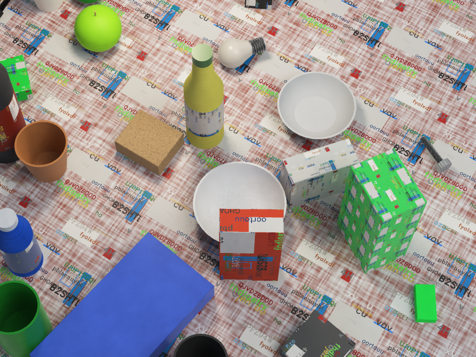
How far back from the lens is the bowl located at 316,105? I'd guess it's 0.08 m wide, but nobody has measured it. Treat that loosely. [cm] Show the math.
Physical span ≈ 12.5 cm
Endpoints: (277, 105), (355, 105)
Apparent span = 355 − 277 = 78 px
Focal length ≈ 1000 px
Distance = focal length × physical span ÷ apparent span = 1000 × 12.5 ÷ 78 = 160.3 cm
